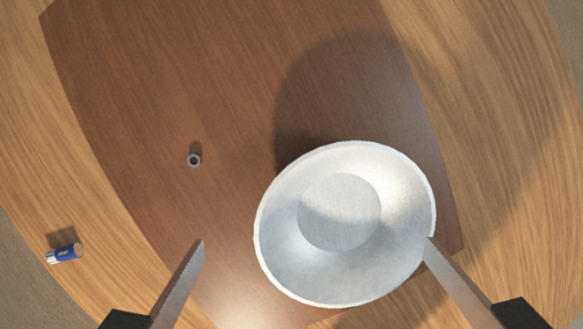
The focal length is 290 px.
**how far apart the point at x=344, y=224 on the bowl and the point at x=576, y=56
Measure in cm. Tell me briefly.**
199 centimetres or so.

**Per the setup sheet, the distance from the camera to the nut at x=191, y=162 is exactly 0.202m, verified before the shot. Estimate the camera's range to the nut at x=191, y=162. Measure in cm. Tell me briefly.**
It's 20.2 centimetres away.

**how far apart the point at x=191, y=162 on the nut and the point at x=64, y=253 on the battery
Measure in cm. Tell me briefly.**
It comes to 16.6 centimetres.

